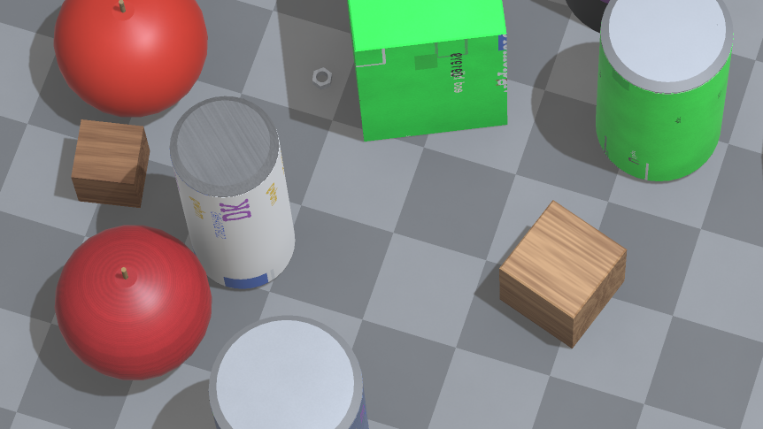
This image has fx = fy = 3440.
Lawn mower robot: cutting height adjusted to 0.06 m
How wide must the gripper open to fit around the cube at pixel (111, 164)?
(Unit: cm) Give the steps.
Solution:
Depth ~ 177.2 cm
Edge pixels: (74, 159), (146, 167)
Size in pixels = sqrt((146 - 74)**2 + (167 - 159)**2) = 72 px
Physical size = depth * size in pixels / focal length = 177.2 * 72 / 3440 = 3.7 cm
